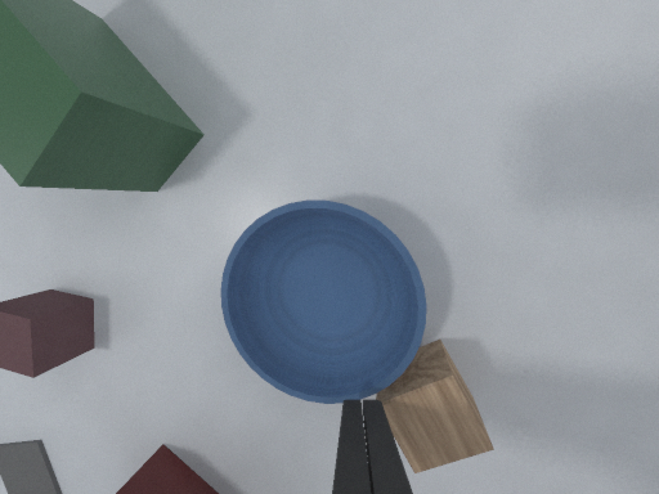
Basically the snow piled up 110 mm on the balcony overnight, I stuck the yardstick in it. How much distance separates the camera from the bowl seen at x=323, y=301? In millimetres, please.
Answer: Looks like 139 mm.
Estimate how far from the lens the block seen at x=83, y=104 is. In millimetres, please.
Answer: Roughly 91 mm.
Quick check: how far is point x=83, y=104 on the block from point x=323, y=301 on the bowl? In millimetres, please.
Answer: approx 111 mm
